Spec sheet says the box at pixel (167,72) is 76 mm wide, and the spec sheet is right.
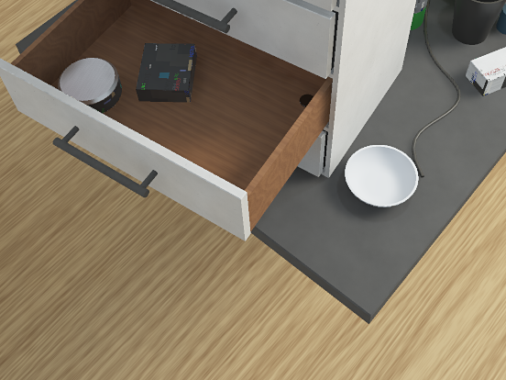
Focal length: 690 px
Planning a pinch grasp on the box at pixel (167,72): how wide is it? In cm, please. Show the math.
Actual size = 7.6 cm (as stated)
No estimate is needed, so the answer is 7.6 cm.
